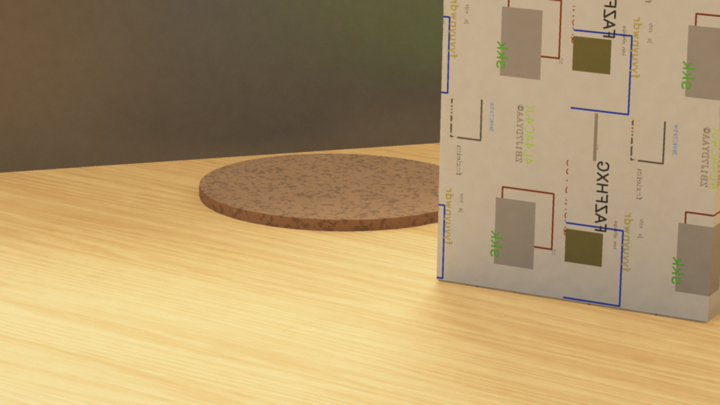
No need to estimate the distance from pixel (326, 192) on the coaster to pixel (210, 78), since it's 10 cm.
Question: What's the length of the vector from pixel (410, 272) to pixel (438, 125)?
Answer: Approx. 22.1 cm.

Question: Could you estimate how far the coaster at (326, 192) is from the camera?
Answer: Approx. 98.5 cm.

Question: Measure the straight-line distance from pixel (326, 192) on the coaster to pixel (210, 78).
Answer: 10 cm.

